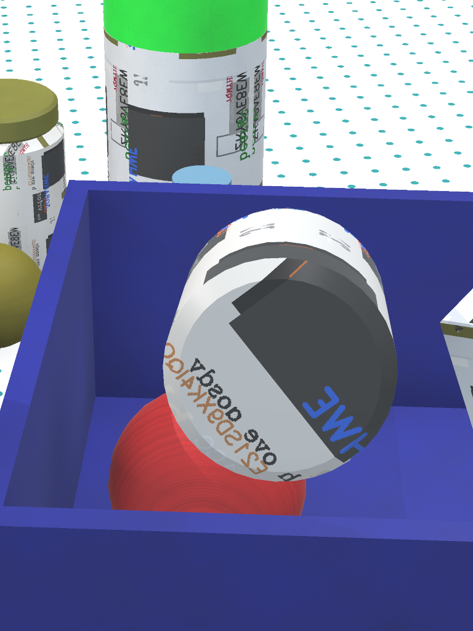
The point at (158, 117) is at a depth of 761 mm.
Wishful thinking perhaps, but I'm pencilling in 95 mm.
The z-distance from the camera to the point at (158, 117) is 761 mm.
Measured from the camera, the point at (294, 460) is 511 mm away.
